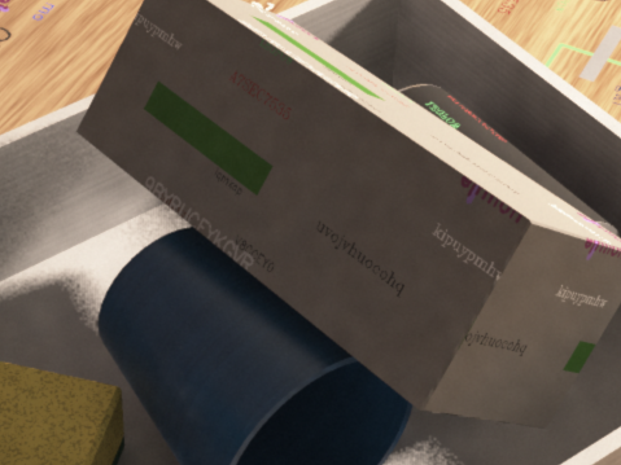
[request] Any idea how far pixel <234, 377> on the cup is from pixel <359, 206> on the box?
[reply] 2.9 inches
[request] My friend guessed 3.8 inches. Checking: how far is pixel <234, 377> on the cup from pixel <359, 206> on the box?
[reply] 2.9 inches
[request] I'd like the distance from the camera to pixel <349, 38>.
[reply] 32.5 inches
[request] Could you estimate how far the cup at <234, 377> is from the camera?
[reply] 25 inches
